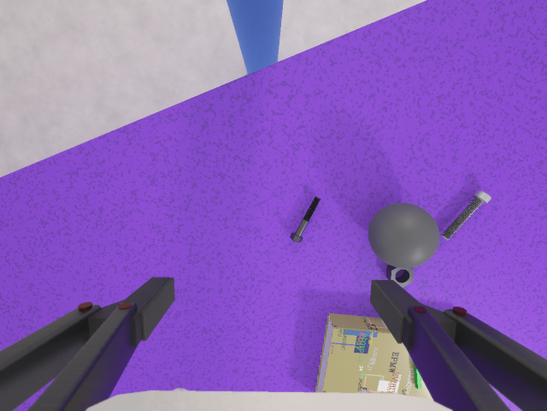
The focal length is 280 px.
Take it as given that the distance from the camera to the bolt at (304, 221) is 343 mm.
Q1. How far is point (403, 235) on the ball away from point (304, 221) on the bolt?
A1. About 111 mm.

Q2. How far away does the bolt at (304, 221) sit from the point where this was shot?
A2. 343 mm.

